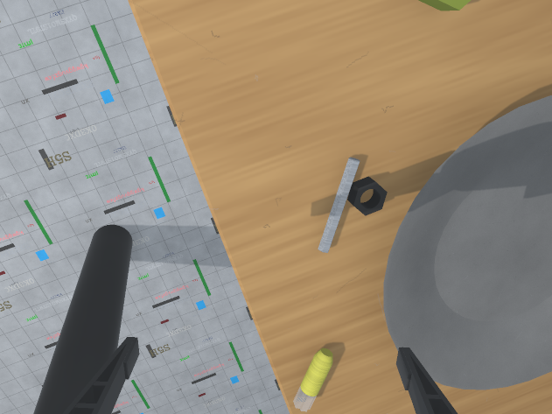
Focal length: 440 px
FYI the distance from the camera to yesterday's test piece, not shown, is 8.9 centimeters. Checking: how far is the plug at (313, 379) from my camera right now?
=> 30.7 centimeters
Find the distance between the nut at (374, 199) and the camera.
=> 27.1 centimeters
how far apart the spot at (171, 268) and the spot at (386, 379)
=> 81.2 centimeters
